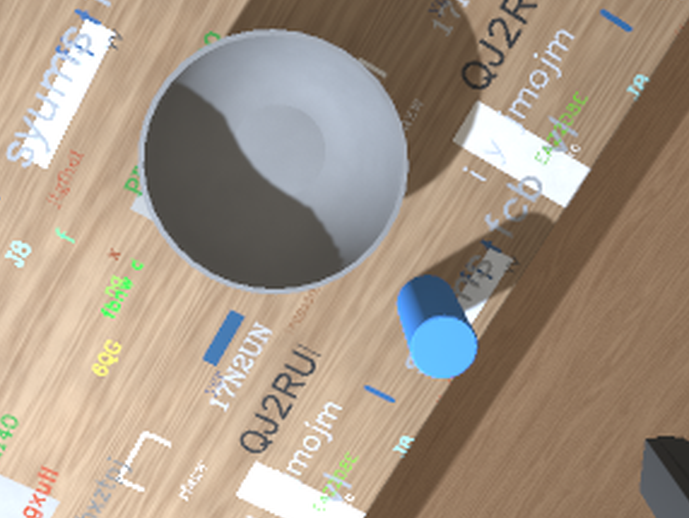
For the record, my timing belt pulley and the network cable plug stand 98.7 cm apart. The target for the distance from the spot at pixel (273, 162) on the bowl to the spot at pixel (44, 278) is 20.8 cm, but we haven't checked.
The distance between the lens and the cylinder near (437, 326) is 40.6 cm.
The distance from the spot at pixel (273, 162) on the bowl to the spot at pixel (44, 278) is 15.8 cm.
